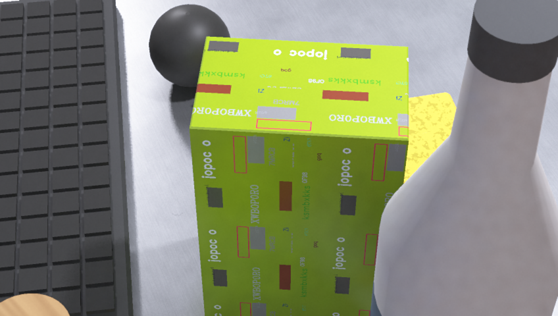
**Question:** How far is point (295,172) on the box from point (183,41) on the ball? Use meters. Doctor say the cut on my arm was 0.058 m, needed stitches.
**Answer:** Around 0.22 m, point to point.

